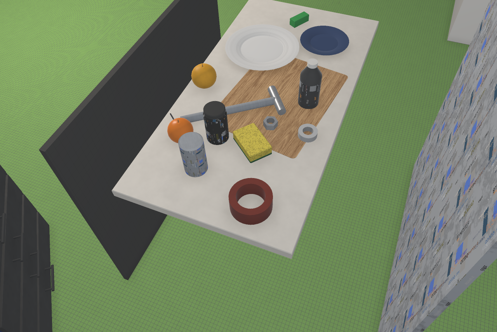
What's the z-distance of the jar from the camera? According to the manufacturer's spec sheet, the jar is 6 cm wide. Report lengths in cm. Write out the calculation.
Real size = 6.0 cm (from the question)
Opposite edges: (204, 124), (227, 121)
Apparent size = √((227 - 204)² + (124 - 121)²) = 23 px
Focal length ≈ 420 px
Distance from the camera = focal length · real size / apparent size = 420 · 6.0 / 23 = 109.6 cm
